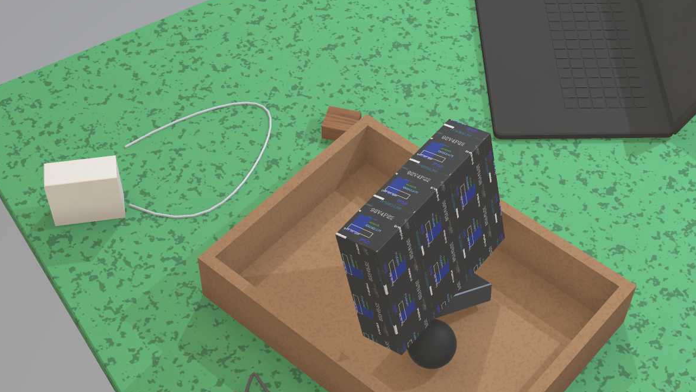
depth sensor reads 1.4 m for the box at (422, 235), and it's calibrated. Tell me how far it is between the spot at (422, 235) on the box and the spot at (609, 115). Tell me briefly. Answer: 0.52 m
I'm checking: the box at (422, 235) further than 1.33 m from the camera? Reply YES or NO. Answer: YES
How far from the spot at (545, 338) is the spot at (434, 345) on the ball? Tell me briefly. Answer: Straight line: 0.17 m.
